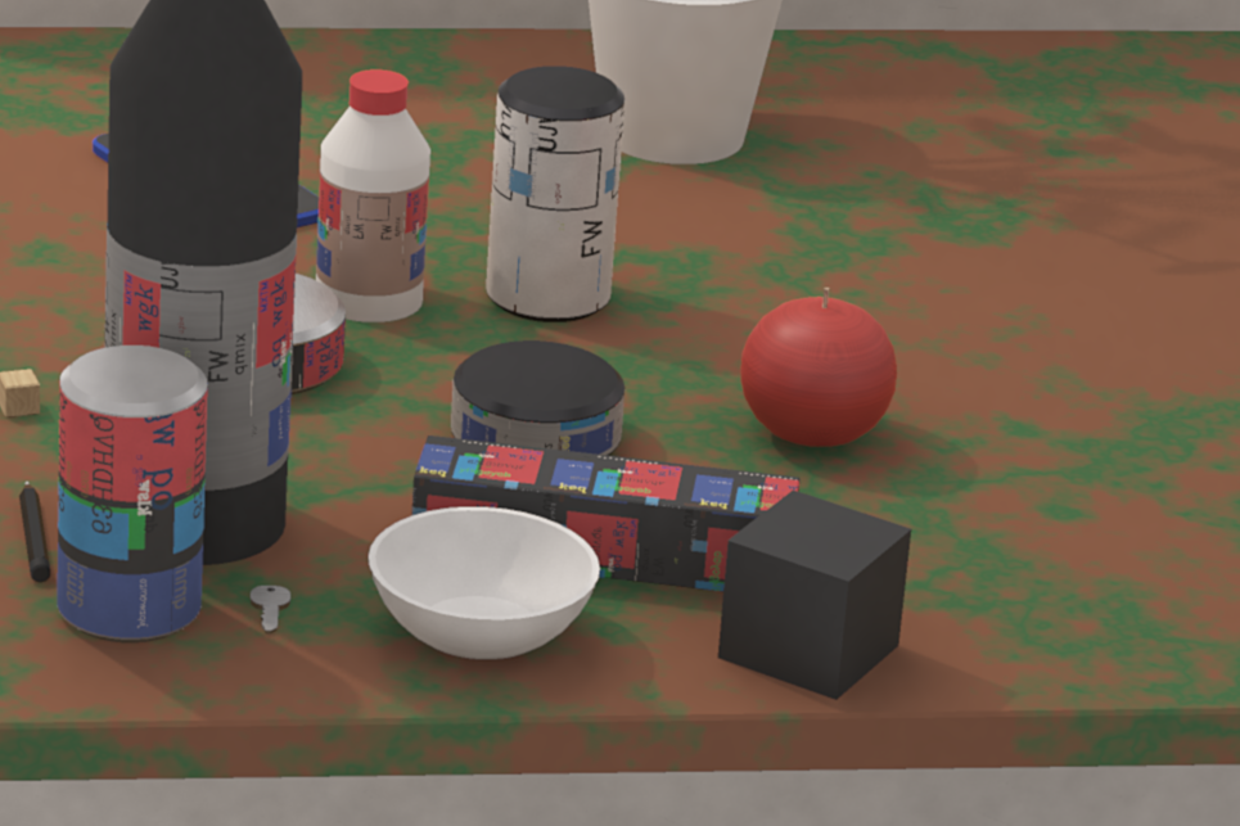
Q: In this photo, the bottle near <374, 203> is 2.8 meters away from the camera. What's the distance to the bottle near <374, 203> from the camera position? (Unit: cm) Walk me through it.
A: Distance: about 280.0 cm (your figure)
No estimate is needed, so the answer is 280.0 cm.
